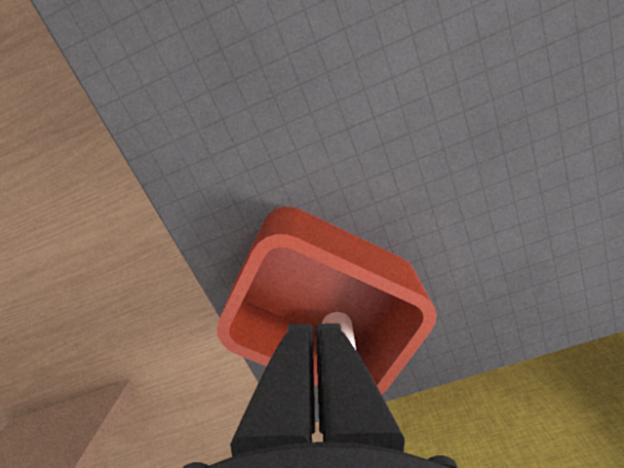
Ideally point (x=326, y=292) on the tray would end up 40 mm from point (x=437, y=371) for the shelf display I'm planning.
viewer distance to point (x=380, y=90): 170 mm
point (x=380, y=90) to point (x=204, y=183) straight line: 97 mm
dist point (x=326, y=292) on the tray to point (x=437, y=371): 92 mm
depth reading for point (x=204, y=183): 187 mm
